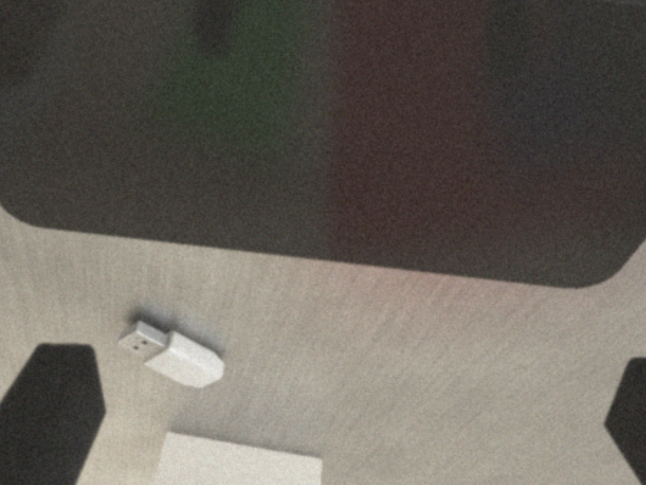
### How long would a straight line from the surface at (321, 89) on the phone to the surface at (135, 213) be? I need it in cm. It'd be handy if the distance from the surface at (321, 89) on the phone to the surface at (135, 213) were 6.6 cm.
roughly 5.7 cm

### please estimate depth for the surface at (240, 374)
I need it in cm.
roughly 20.2 cm

